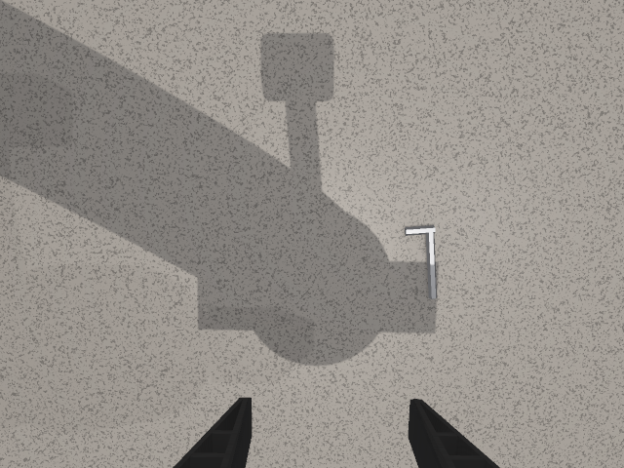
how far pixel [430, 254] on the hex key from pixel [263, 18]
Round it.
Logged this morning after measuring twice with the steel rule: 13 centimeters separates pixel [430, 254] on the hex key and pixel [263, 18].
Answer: 13 centimeters.
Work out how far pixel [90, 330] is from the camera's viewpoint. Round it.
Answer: 22 centimeters.
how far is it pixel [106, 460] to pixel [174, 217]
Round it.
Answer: 13 centimeters.
